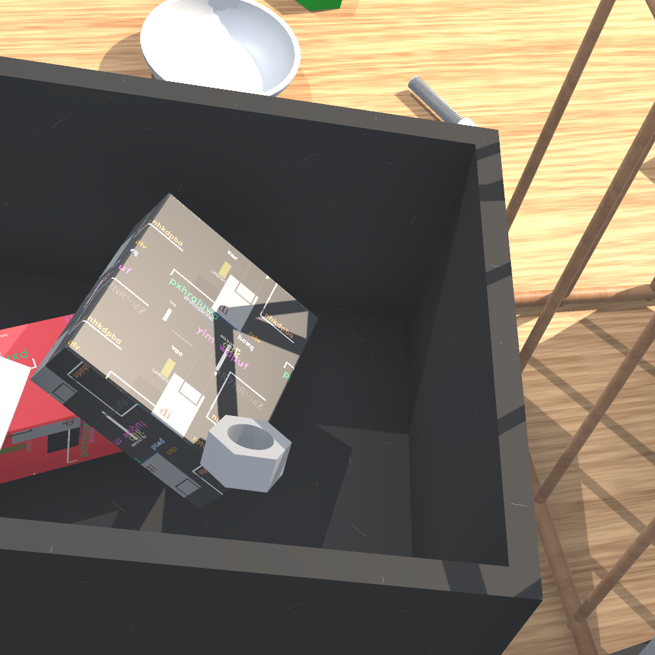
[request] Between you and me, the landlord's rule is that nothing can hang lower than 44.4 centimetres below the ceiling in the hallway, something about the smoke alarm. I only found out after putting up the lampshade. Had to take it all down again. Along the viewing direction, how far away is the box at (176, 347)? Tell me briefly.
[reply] Estimated at 46.5 centimetres.
